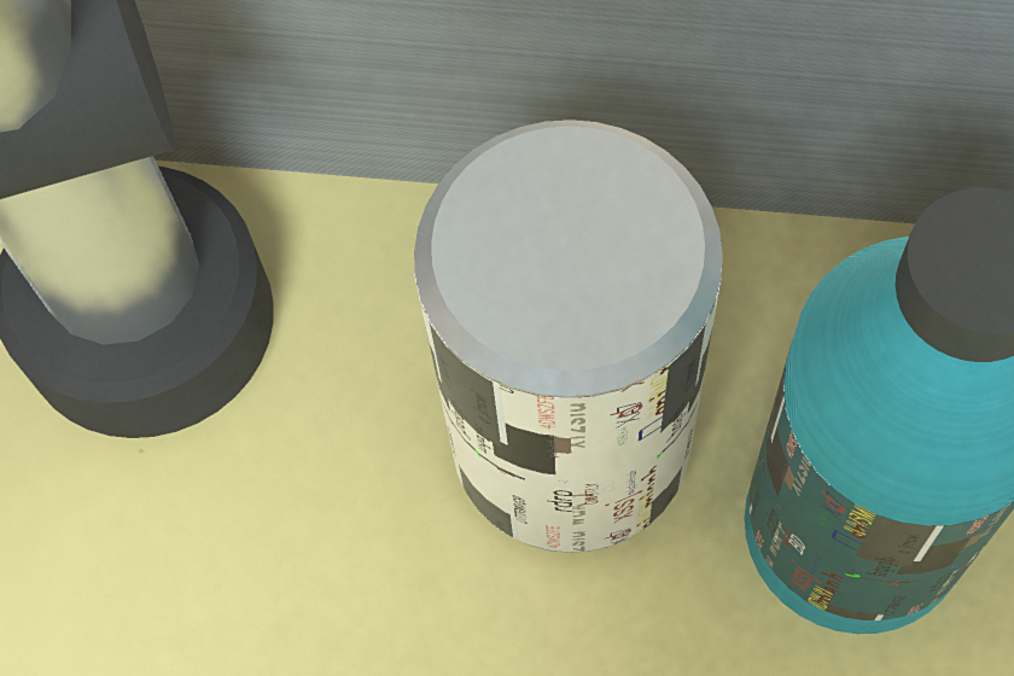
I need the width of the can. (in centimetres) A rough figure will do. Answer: ~6 centimeters.
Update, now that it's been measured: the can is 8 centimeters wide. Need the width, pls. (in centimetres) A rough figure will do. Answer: 8 centimeters.
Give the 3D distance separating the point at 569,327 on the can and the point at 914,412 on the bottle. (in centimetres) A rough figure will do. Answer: ~9 centimeters.
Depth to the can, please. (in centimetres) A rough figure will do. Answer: ~42 centimeters.
